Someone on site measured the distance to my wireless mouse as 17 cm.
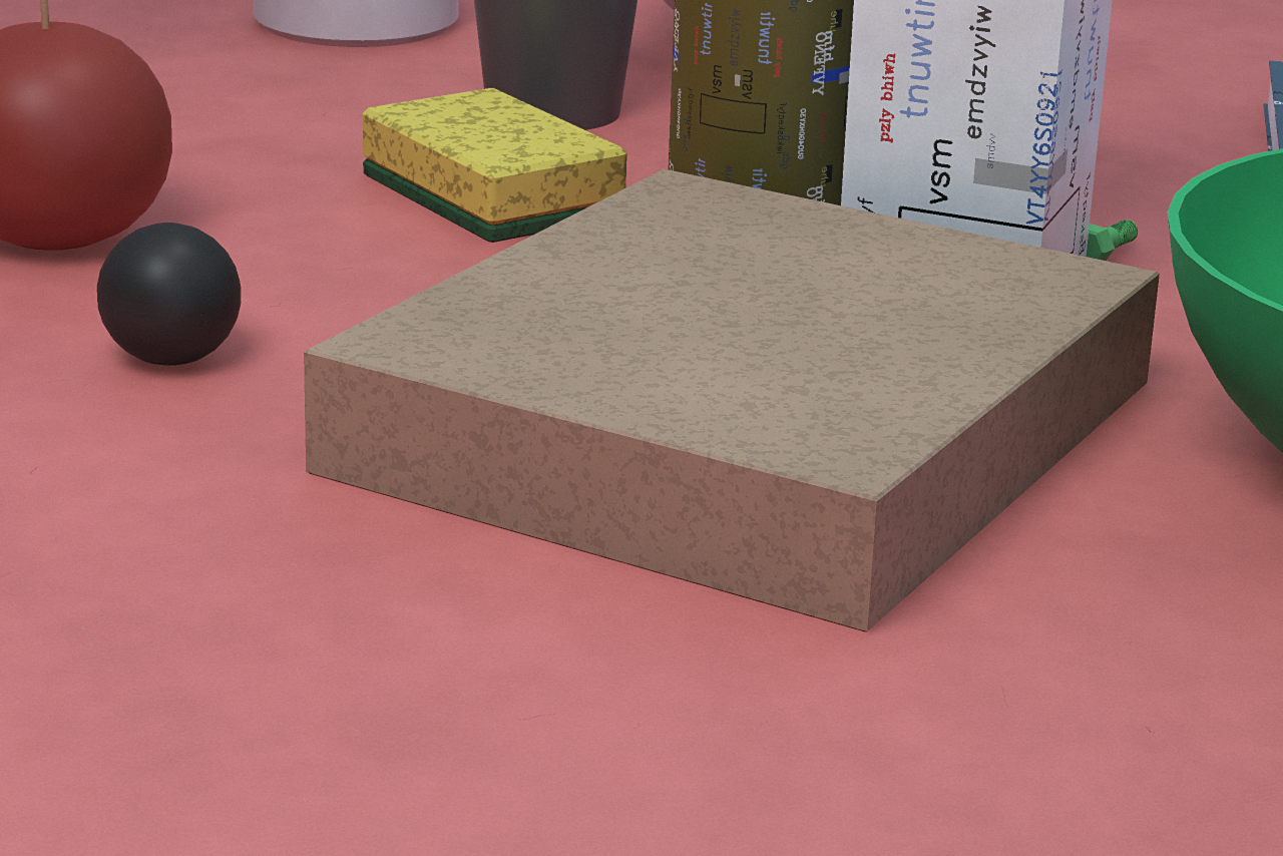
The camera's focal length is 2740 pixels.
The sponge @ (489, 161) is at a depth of 94 cm.
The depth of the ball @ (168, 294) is 80 cm.
